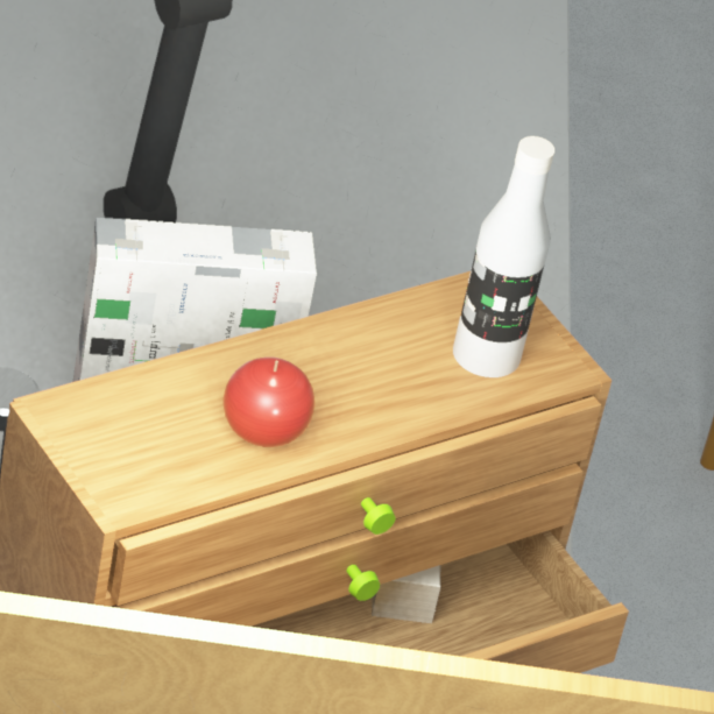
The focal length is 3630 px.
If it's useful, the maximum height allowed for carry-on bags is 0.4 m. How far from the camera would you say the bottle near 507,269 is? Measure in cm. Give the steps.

True size ≈ 5.9 cm
Edge pixels: (477, 248), (544, 265)
Apparent size = √((544 - 477)² + (265 - 248)²) = 69 px
Distance = focal length · true size / apparent size = 3630 · 5.9 / 69 = 310.4 cm
